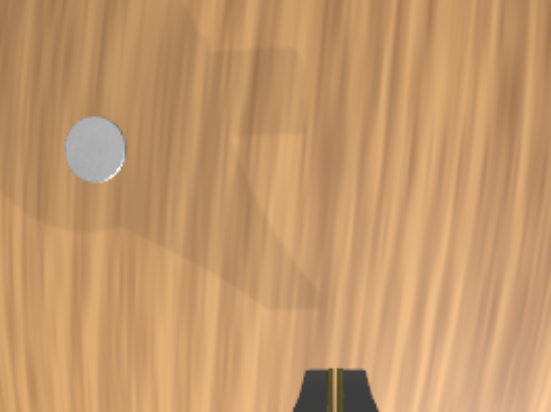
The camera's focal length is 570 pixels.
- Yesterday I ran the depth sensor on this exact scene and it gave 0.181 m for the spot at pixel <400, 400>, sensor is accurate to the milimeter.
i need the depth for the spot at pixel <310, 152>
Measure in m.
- Approximately 0.171 m.
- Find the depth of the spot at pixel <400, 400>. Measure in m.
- 0.181 m.
